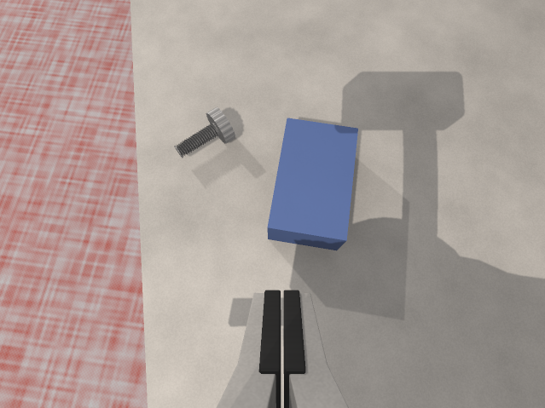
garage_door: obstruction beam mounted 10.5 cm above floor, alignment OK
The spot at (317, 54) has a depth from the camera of 21.4 cm.
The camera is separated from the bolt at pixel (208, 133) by 18.3 cm.
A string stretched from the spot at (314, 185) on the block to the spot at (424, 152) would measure 7.6 cm.
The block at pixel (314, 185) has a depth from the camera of 16 cm.
